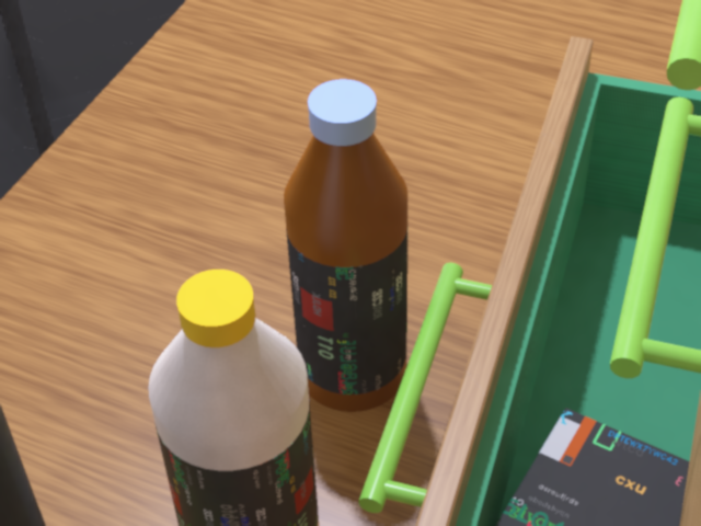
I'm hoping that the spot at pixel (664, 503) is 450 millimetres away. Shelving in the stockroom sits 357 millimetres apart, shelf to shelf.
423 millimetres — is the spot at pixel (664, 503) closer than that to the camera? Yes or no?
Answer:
No
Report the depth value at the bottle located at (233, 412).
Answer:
508 millimetres
